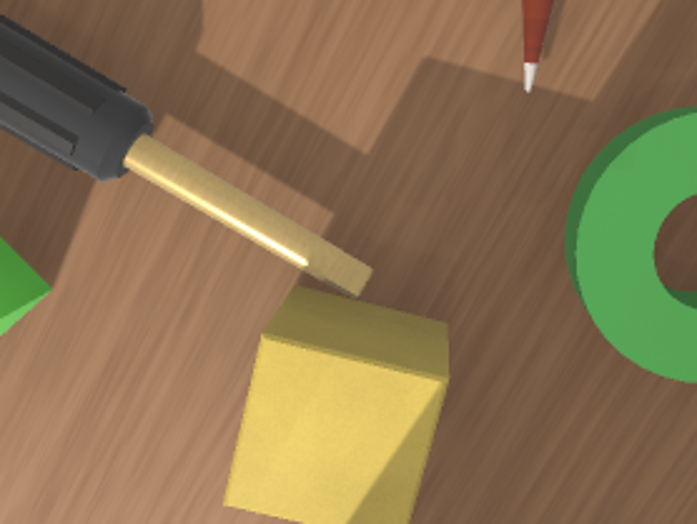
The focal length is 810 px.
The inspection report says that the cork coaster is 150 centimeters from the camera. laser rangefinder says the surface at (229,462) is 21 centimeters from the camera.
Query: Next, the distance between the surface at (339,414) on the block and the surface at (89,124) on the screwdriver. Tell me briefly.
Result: I get 7.8 centimeters.
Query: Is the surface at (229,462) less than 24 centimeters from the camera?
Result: yep
